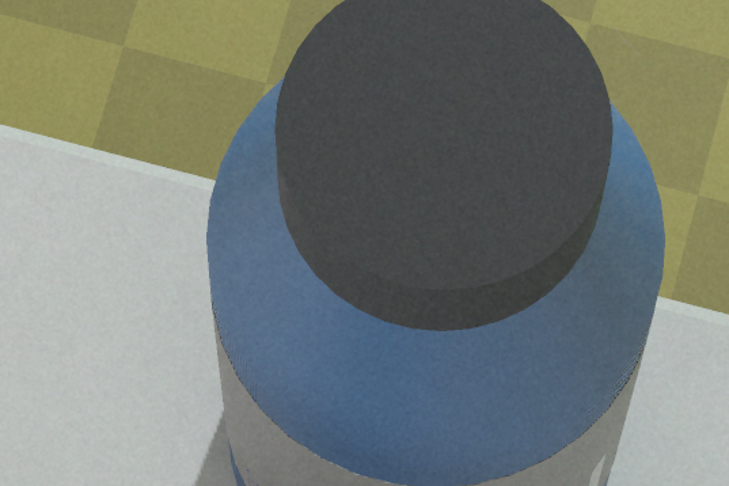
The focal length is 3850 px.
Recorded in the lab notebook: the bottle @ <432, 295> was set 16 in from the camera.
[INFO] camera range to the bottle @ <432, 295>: 16 in
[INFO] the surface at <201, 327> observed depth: 21.1 in
